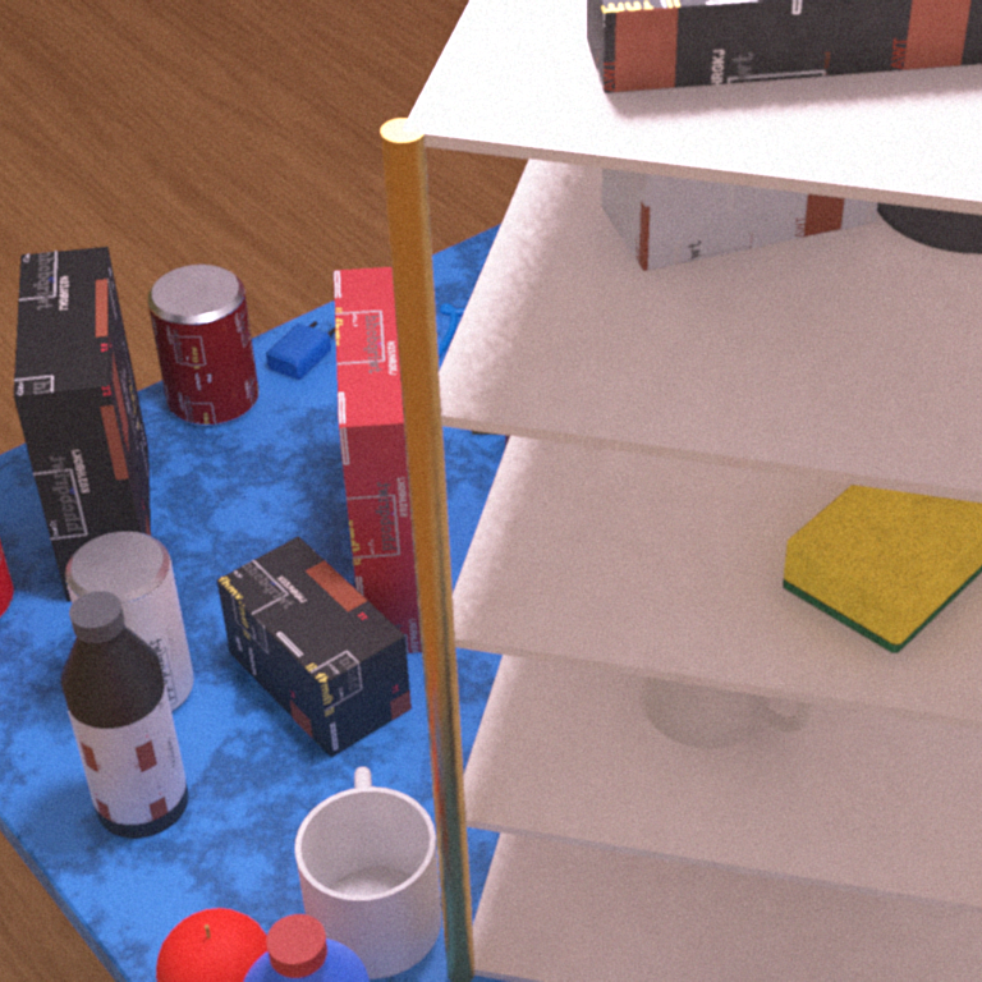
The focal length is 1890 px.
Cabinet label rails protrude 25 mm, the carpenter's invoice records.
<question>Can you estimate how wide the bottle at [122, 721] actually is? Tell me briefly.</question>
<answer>About 58 mm across.</answer>
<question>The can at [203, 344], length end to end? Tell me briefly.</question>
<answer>Roughly 126 mm.</answer>
